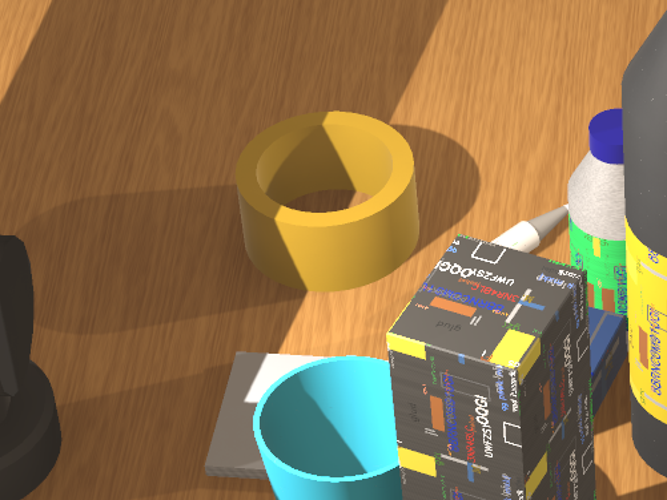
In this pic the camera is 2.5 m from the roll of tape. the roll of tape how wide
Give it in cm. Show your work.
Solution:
Depth = 250.0 cm (given)
Endpoints: (241, 212), (415, 190)
Span in the image = sqrt((415 - 241)^2 + (212 - 190)^2) = 175 px
Focal length ≈ 3340 px
Actual span = depth * span in the image / focal length = 250.0 * 175 / 3340 = 13.1 cm
